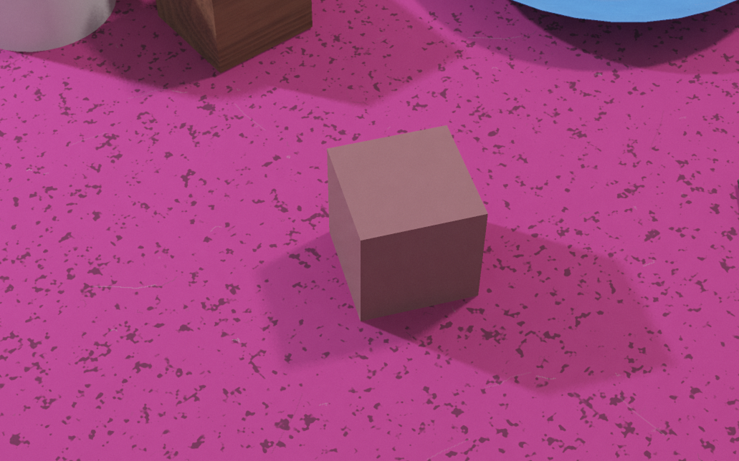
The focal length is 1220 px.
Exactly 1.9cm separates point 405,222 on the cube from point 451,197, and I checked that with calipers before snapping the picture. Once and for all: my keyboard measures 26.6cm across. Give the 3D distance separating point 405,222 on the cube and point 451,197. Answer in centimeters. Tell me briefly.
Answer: Straight-line distance, point 405,222 on the cube to point 451,197: 1.9cm.
